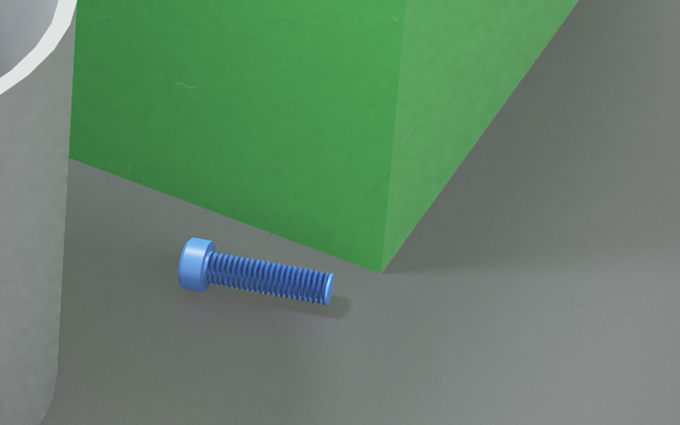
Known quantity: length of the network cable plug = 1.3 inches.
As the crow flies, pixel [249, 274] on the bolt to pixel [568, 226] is 3.4 inches.
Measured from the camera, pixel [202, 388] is 9.8 inches away.
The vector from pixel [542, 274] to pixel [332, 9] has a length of 3.5 inches.
